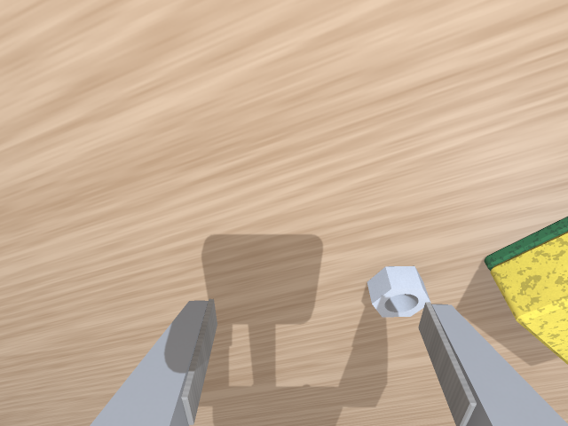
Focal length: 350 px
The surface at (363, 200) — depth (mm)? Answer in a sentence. In camera coordinates, the surface at (363, 200) has a depth of 147 millimeters.
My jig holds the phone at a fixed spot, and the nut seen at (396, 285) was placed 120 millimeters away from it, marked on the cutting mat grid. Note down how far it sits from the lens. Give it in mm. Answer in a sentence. The nut seen at (396, 285) is at a depth of 120 millimeters.
